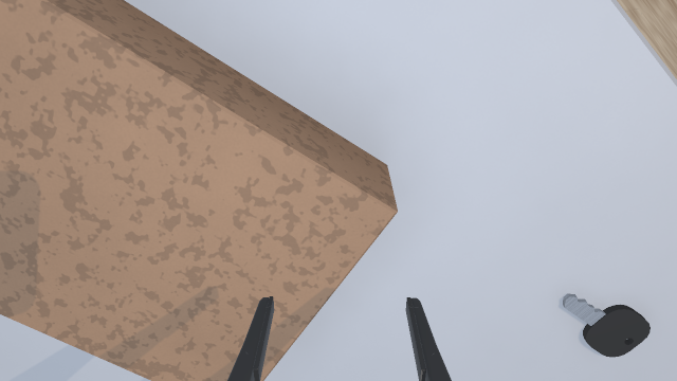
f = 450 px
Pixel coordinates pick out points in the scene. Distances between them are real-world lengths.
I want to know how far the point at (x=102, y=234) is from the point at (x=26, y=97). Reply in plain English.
Estimated: 45 millimetres.
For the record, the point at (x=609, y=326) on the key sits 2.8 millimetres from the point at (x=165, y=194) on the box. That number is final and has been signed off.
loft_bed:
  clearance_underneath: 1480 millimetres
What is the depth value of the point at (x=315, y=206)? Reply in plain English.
It's roughly 138 millimetres from the lens.
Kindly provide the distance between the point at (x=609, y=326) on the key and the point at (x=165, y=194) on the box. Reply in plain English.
2.8 millimetres can't be right. It looks like about 194 millimetres.
